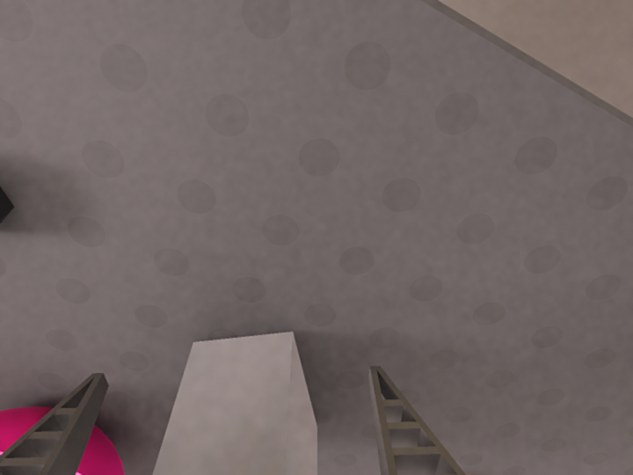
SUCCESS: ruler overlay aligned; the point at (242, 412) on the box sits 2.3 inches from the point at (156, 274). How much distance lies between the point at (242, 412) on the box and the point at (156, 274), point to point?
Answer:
2.3 inches
